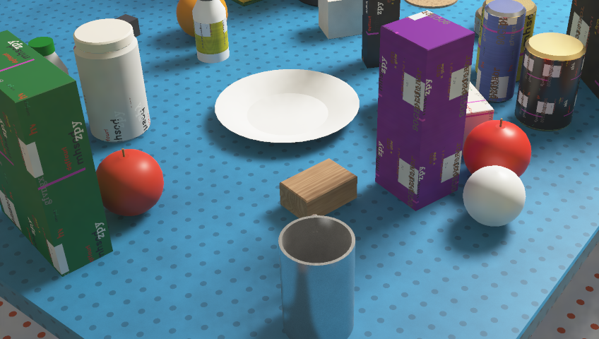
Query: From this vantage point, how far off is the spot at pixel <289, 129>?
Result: Looks like 40.8 in.
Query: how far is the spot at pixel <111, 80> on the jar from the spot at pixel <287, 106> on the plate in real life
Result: I get 9.7 in.
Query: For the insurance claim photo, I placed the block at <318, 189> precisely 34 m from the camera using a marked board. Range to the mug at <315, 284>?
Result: It's 26.8 in away.
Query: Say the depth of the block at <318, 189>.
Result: 34 m can't be right. It looks like about 34.5 in.
